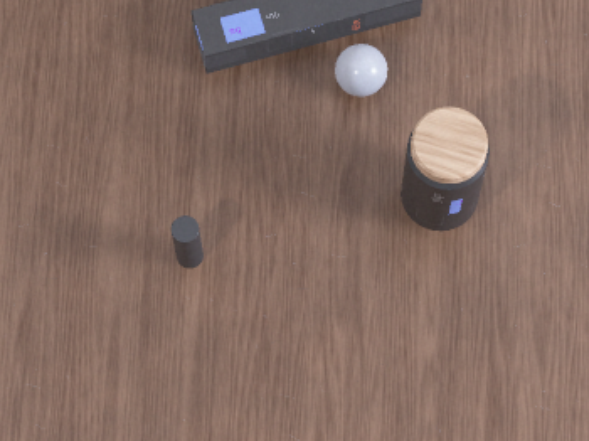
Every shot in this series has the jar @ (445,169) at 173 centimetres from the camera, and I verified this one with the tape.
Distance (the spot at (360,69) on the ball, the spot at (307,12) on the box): 7 centimetres
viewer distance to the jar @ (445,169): 173 centimetres
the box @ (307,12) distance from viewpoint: 188 centimetres
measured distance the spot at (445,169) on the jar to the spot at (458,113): 5 centimetres
